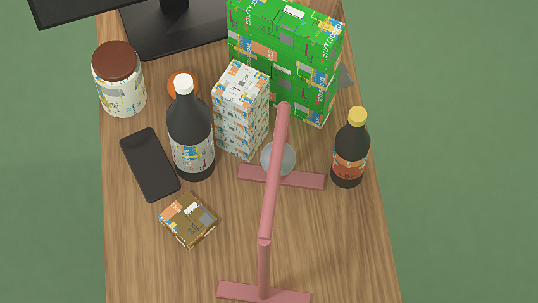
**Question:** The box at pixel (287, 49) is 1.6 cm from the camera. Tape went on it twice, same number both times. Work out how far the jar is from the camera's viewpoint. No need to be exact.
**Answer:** Approximately 1.6 meters.

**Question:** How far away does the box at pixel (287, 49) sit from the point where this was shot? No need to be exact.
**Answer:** It looks closer to 1.6 meters, so I'd double-check that 1.6 cm.

